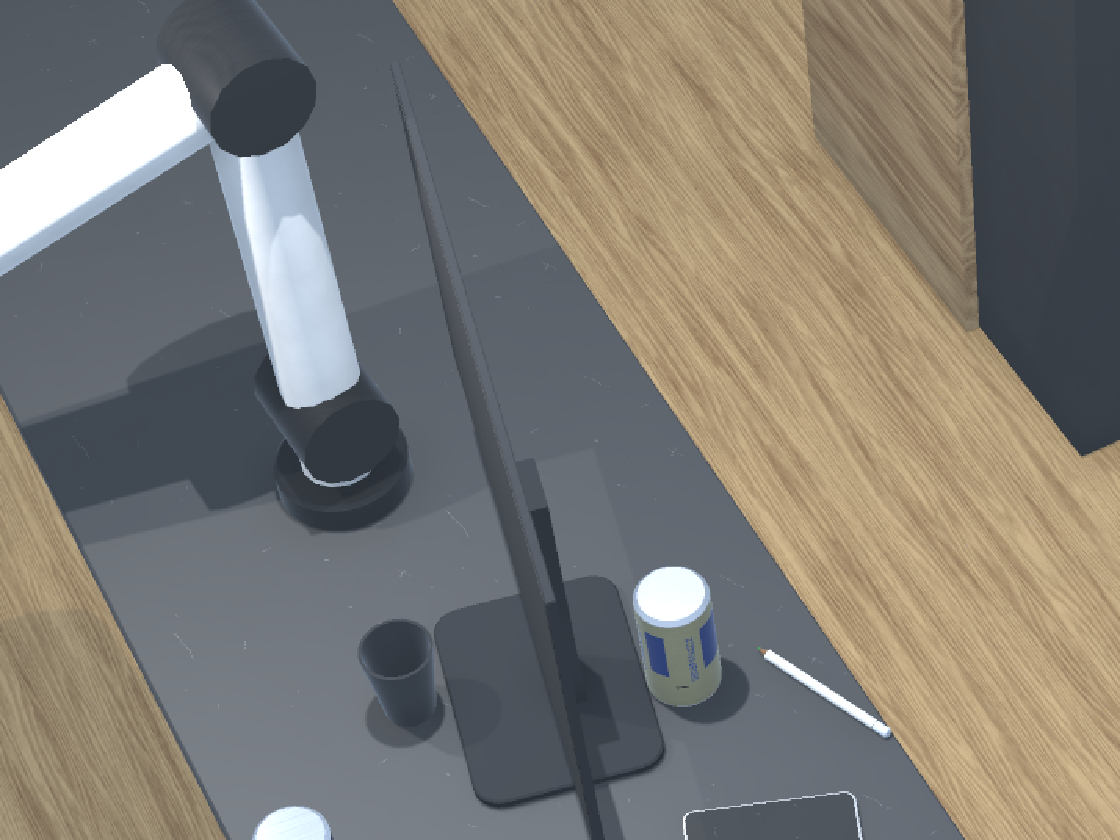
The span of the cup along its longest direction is 0.09 m.
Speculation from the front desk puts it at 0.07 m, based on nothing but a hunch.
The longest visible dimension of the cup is 0.09 m.
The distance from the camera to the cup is 3.17 m.
